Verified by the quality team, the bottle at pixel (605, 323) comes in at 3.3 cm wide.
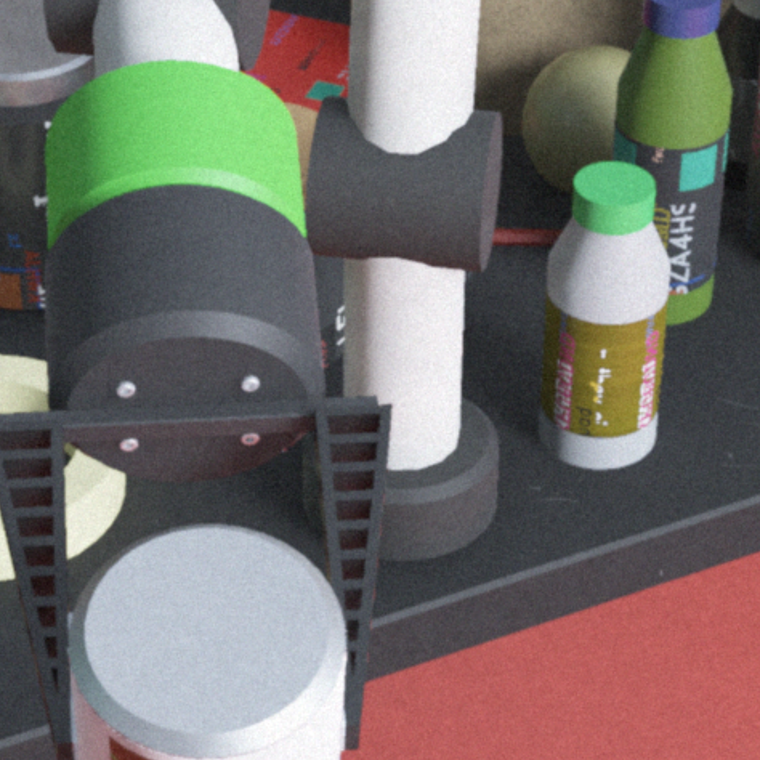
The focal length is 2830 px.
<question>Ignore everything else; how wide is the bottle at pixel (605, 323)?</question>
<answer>3.3 cm.</answer>
